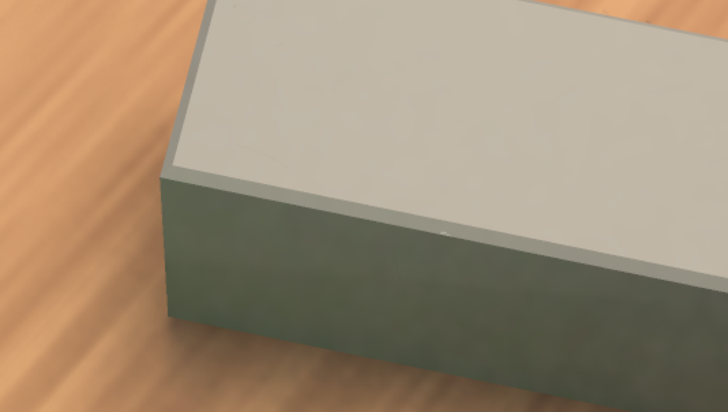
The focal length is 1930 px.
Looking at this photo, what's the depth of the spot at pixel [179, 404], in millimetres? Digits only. 307
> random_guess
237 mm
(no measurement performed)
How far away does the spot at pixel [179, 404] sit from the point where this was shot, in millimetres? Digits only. 307
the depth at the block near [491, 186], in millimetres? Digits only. 268
